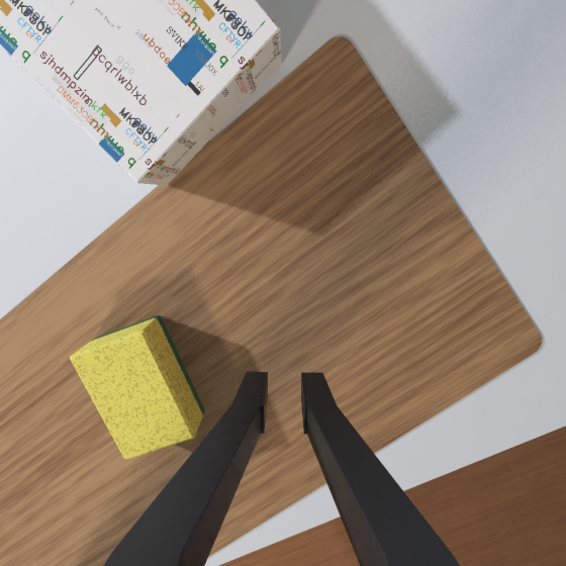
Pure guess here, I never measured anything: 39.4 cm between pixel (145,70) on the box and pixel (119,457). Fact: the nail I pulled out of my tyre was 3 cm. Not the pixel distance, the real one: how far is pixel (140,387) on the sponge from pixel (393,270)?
Around 19.7 cm, point to point.
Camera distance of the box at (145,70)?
Around 19 cm.
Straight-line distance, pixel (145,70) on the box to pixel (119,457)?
The distance is about 28.9 cm.
